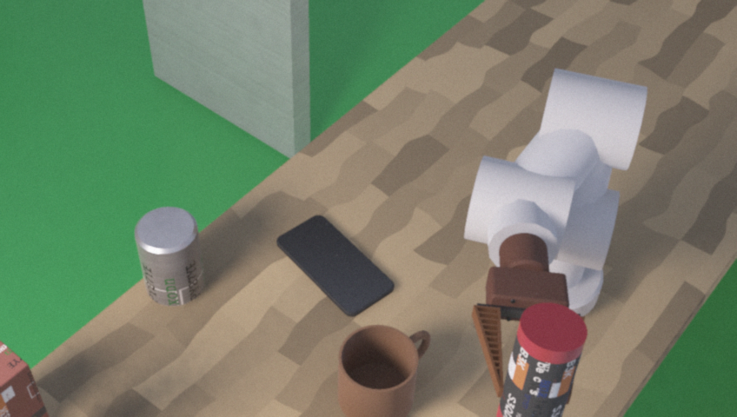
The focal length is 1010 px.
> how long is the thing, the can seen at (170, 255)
Somewhere around 125 millimeters.
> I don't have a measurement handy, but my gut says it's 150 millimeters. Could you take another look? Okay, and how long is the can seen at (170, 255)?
Around 125 millimeters, longest side.
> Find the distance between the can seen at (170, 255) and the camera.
Its depth is about 1175 millimeters.
